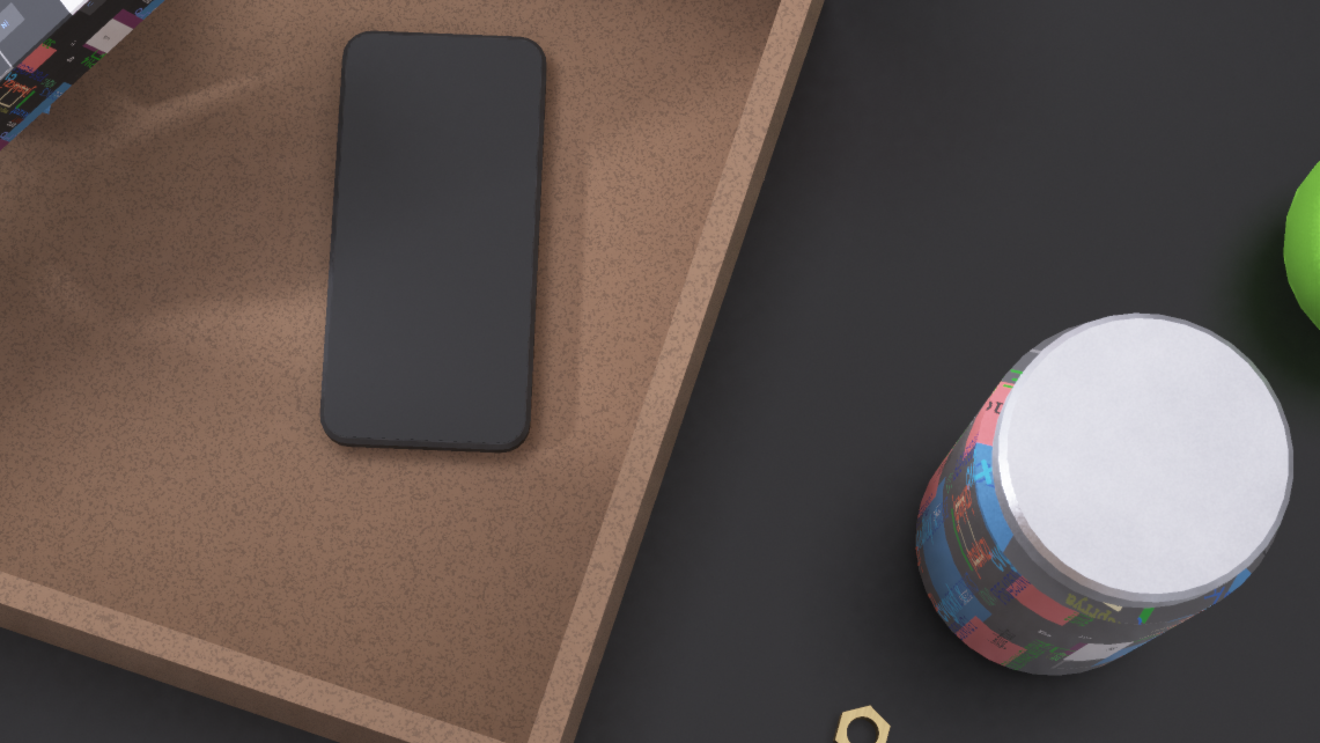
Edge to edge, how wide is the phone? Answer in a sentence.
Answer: The true width of the phone is 7 cm.
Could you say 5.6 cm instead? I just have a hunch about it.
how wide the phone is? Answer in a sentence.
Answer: The span of the phone from edge to edge is 7 cm.
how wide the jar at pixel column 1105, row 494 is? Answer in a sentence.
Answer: The span of the jar at pixel column 1105, row 494 from edge to edge is 8.6 cm.
